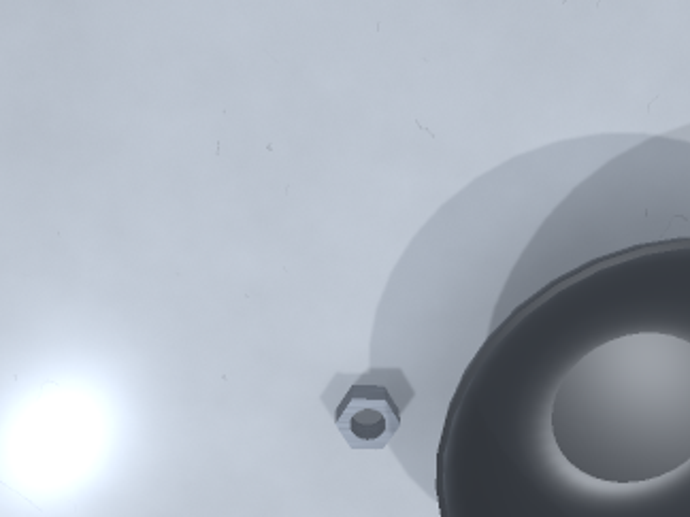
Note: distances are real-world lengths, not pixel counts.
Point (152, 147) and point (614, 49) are 0.187 m apart.
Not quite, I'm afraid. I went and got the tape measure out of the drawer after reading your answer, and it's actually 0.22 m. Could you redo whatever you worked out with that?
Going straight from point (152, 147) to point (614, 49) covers 0.22 m.
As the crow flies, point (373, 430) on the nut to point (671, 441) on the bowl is 0.168 m.
